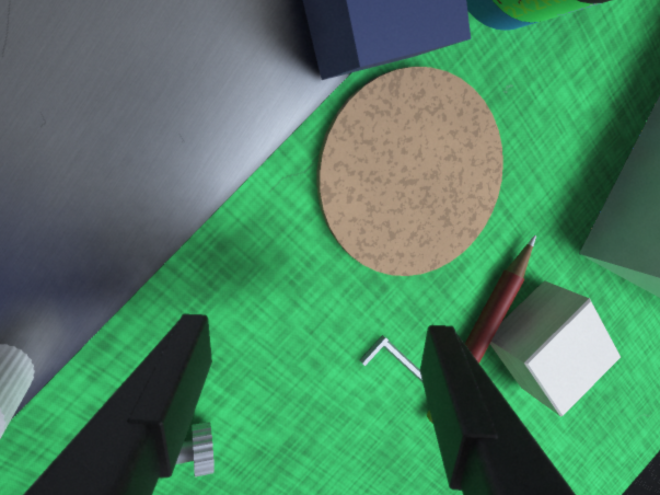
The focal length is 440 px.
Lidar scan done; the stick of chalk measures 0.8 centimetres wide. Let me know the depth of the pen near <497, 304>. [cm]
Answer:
21.1
